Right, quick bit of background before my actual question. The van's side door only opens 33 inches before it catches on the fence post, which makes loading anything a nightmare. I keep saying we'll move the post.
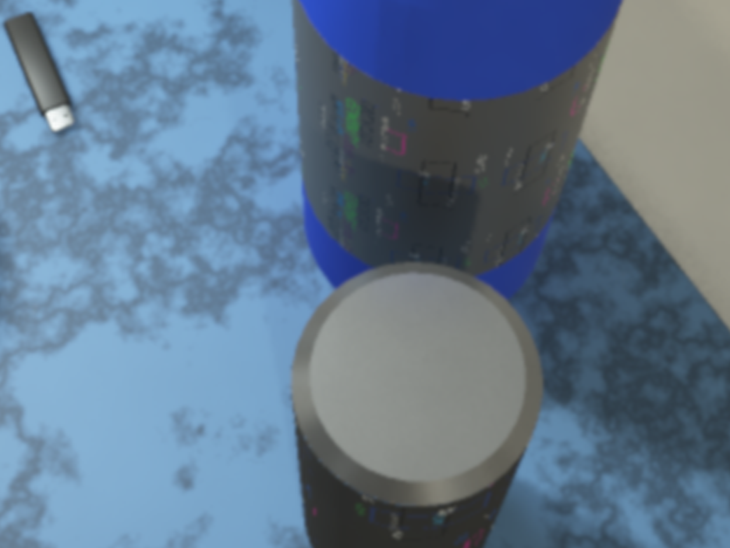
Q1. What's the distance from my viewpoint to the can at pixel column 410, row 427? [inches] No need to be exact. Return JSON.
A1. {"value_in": 13}

